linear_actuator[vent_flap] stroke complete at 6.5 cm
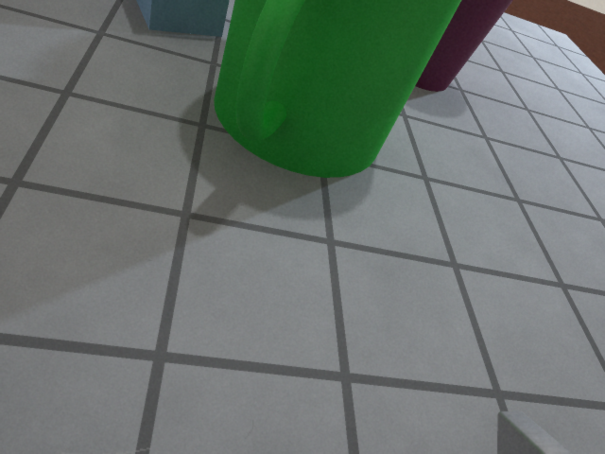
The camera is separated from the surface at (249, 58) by 14.3 cm.
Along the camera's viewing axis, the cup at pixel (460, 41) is 28.8 cm out.
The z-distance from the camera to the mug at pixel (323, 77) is 17.8 cm.
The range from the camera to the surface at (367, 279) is 18 cm.
